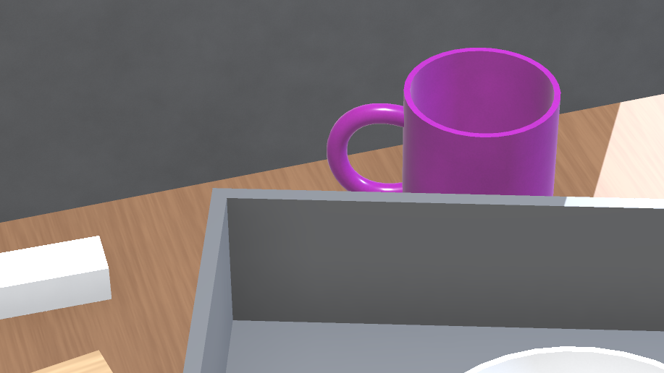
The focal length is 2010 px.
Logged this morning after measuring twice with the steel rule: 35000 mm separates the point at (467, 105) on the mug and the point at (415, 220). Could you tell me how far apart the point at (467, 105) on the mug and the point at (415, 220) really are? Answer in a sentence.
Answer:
It looks closer to 115 mm, so I'd double-check that 35000 mm.
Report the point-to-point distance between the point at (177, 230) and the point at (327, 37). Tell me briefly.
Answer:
roughly 449 mm
